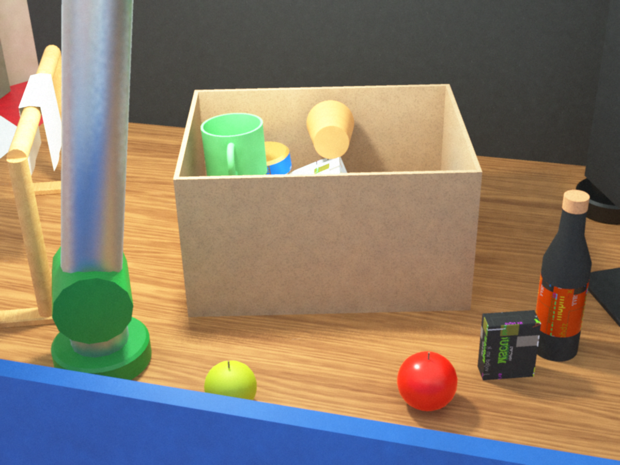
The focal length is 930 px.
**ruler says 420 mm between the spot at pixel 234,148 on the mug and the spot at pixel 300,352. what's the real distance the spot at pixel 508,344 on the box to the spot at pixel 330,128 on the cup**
592 mm

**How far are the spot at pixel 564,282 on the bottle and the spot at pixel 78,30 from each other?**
904 mm

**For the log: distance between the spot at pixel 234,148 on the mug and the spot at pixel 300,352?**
420 mm

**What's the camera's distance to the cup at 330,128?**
1918 mm

